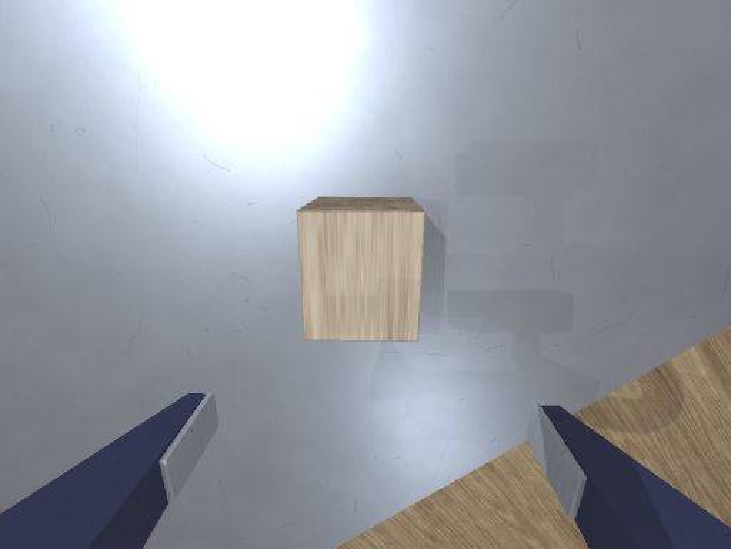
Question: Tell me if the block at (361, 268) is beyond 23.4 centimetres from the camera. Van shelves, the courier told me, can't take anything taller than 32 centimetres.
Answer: no

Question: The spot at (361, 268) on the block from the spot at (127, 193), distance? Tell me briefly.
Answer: Around 16.1 centimetres.

